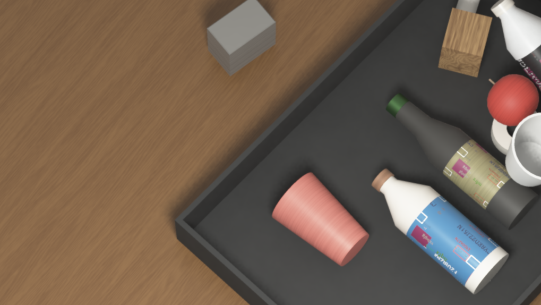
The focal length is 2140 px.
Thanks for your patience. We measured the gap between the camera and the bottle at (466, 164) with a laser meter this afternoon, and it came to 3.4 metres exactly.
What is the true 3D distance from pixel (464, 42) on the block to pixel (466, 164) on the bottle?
about 0.21 metres
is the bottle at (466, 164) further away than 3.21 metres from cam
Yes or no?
yes
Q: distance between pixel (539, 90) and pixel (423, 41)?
about 0.21 metres
